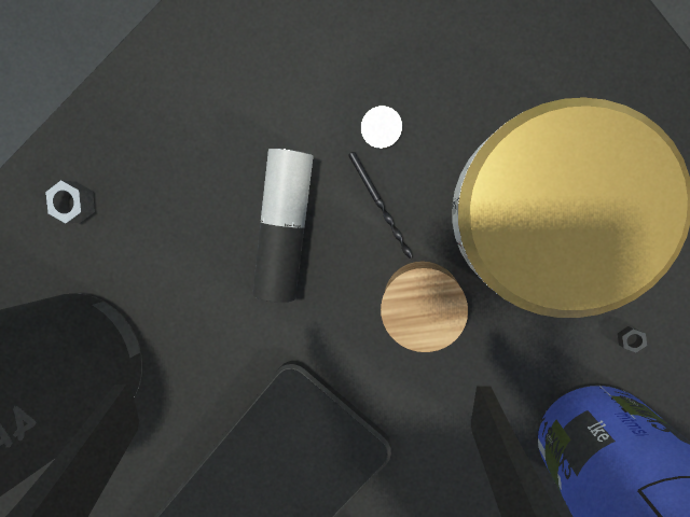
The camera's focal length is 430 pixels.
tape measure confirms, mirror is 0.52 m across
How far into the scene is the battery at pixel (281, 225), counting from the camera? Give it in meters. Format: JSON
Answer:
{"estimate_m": 0.195}
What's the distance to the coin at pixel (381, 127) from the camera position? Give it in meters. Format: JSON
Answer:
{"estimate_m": 0.202}
